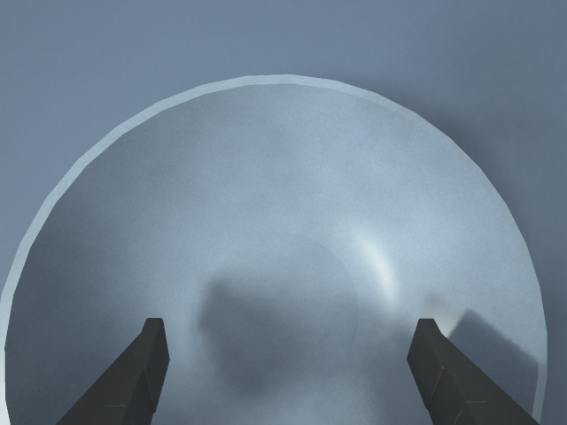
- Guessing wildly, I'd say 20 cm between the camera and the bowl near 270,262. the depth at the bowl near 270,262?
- 15.2 cm
